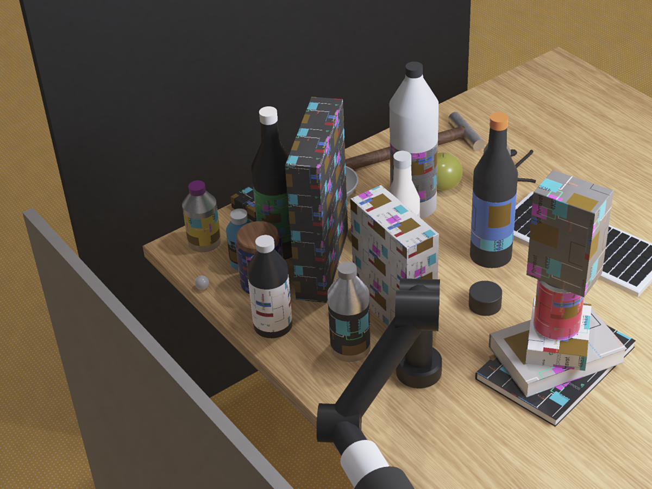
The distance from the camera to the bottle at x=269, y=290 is 1.98m.
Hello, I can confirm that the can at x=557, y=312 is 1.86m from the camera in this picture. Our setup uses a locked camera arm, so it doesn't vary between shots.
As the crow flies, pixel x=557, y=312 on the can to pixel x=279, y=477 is 0.53m.
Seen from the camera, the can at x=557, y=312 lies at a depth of 1.86m.
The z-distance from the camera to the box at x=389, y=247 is 1.93m.
